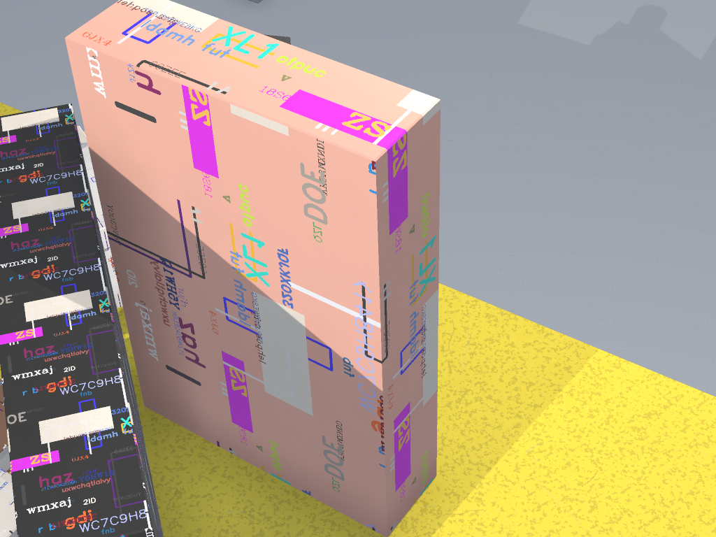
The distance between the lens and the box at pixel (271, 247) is 27.1 inches.
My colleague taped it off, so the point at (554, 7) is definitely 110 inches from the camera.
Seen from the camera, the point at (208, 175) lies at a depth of 27.8 inches.
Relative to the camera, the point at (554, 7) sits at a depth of 110 inches.
